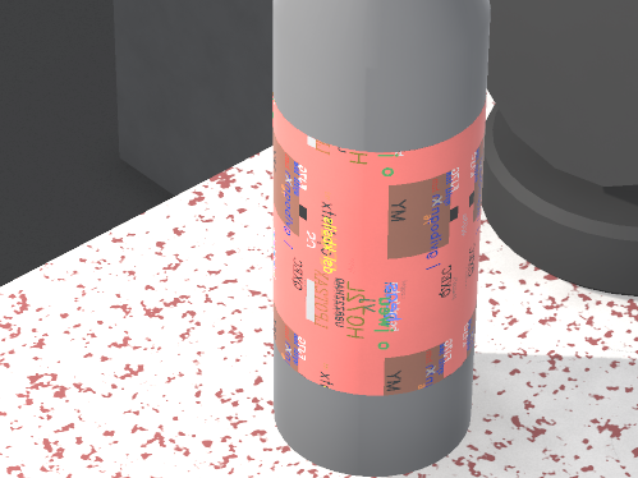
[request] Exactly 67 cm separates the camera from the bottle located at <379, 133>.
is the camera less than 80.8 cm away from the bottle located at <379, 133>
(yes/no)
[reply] Yes
